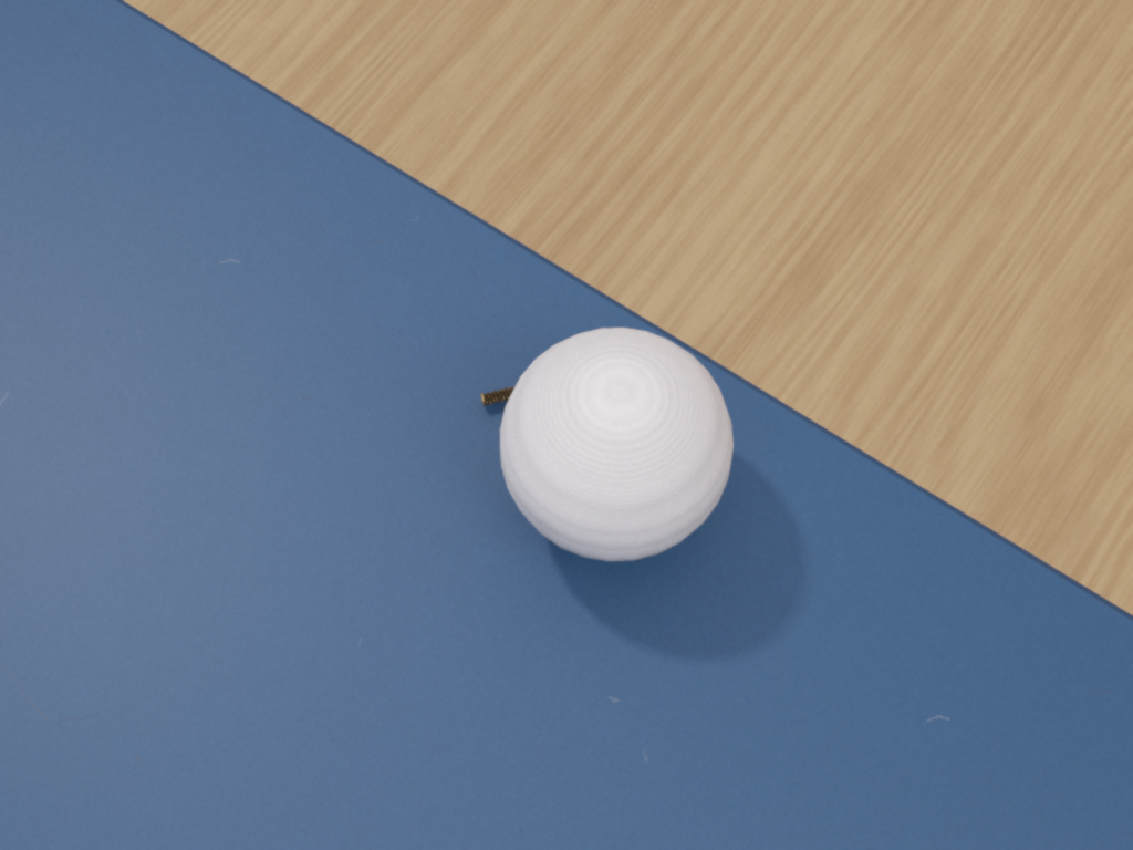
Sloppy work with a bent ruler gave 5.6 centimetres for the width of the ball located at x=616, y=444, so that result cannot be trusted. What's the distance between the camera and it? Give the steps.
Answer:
True size ~ 4.2 cm
Opposite edges: (500, 444), (733, 444)
Size in the image = 733 - 500 = 233 px
Focal length ~ 1750 px
Depth = focal length * true size / size in the image = 1750 * 4.2 / 233 = 31.5 cm
